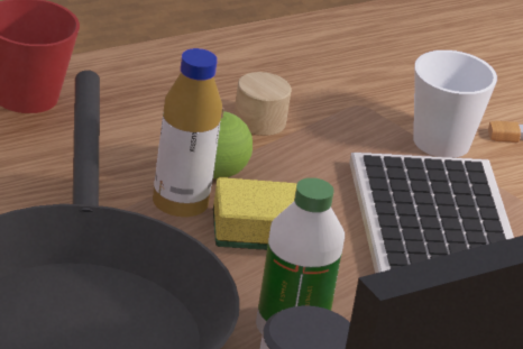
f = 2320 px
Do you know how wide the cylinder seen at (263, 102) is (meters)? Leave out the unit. 0.05
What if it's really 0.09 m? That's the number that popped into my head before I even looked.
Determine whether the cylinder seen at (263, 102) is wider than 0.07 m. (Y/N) N
